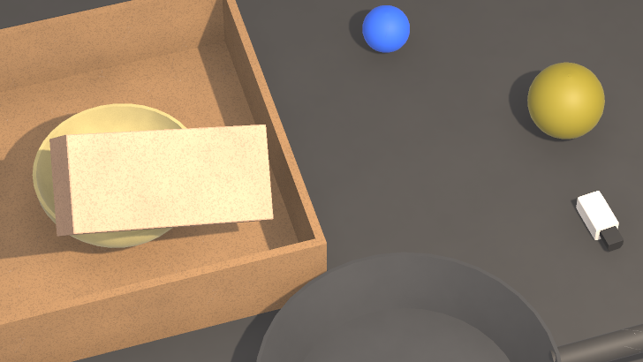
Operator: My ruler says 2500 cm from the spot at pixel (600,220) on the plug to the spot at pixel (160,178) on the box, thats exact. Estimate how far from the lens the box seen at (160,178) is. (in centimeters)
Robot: 161 cm
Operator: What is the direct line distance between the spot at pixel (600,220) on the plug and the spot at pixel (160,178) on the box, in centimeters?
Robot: 2500 cm can't be right. It looks like about 37 cm.
